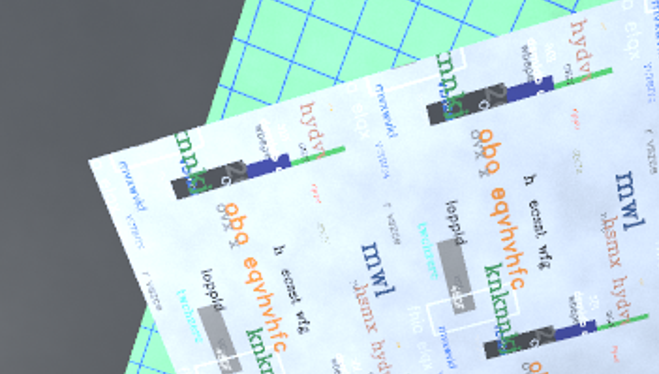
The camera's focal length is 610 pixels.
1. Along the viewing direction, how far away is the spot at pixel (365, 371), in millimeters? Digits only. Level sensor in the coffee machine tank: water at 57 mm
315
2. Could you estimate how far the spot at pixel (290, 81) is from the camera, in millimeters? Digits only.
286
